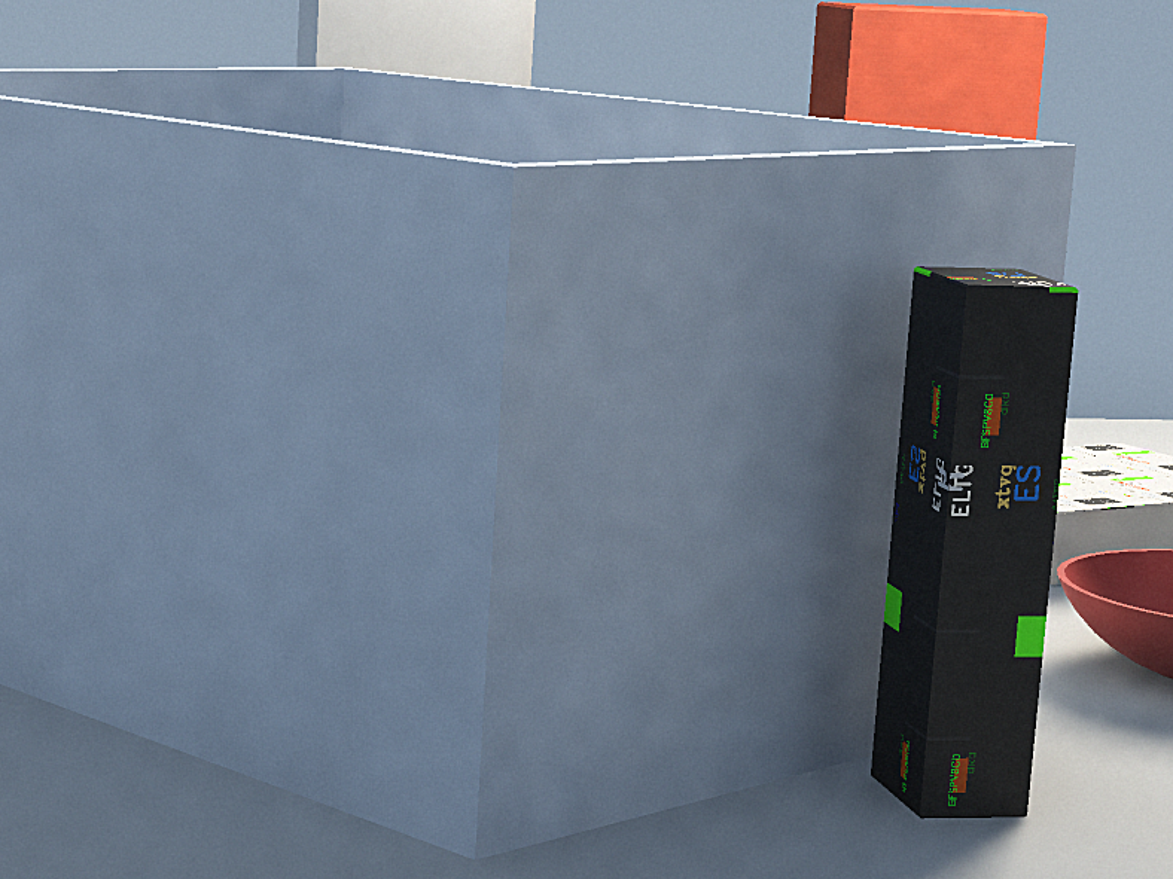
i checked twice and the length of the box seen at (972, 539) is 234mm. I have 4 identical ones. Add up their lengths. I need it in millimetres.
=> 936mm
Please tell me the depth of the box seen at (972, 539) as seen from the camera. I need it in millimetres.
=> 1233mm
